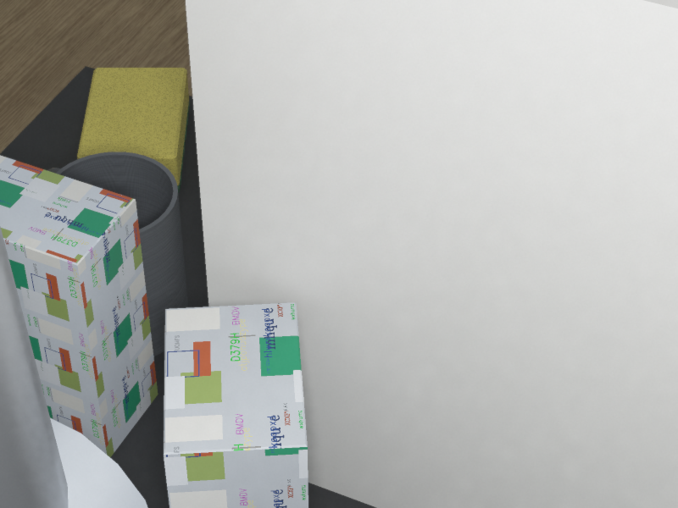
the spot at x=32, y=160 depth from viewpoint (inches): 45.7
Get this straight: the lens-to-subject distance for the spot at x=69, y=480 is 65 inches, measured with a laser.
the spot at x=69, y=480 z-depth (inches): 65
